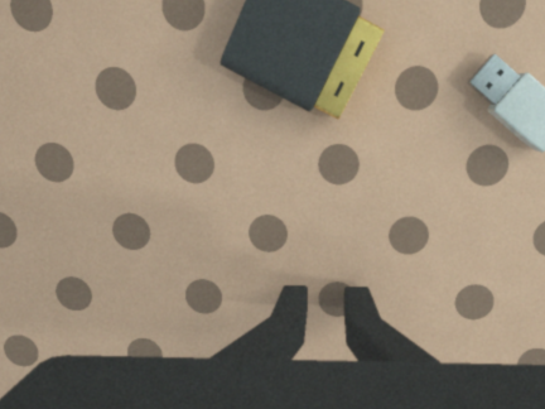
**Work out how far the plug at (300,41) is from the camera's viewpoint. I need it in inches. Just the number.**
5.8

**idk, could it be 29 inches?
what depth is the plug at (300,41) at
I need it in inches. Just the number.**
5.8

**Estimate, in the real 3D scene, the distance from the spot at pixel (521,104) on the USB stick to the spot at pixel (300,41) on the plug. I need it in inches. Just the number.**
3

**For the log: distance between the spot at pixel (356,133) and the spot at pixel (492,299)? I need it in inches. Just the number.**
3.4

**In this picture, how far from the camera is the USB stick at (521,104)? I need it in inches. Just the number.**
5.6

